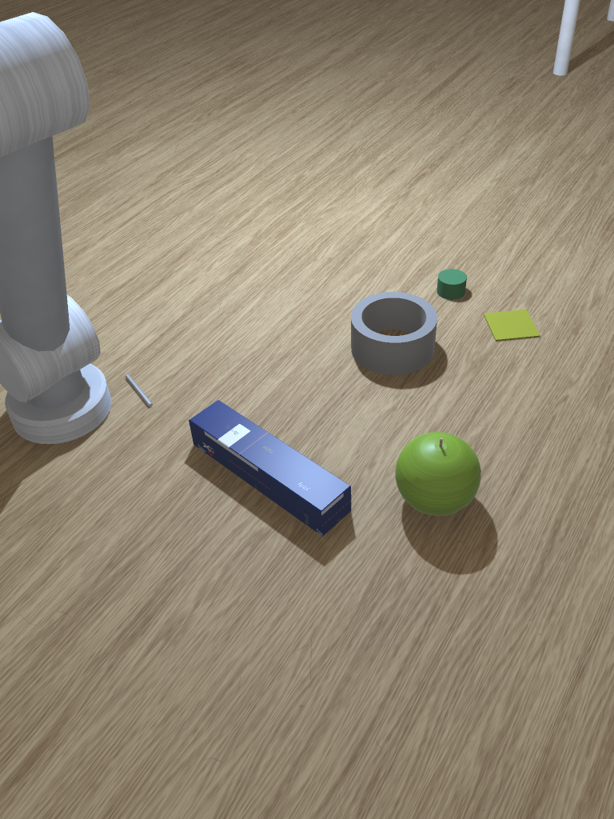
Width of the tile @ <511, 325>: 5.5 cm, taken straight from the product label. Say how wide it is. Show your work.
True span ≈ 5.5 cm (given)
No estimate is needed, so the answer is 5.5 cm.
